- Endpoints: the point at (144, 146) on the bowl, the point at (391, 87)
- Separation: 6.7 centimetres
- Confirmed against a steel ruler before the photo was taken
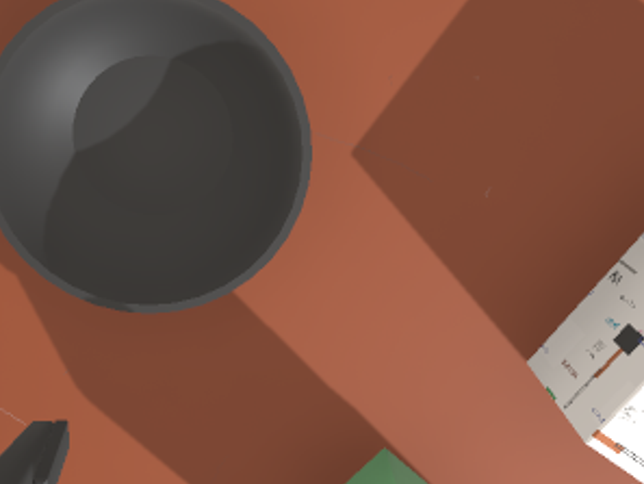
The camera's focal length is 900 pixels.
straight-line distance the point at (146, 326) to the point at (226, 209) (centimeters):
4.4
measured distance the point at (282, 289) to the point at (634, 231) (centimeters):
9.8
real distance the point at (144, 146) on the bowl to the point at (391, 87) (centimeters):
6.7
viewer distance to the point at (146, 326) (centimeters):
25.5
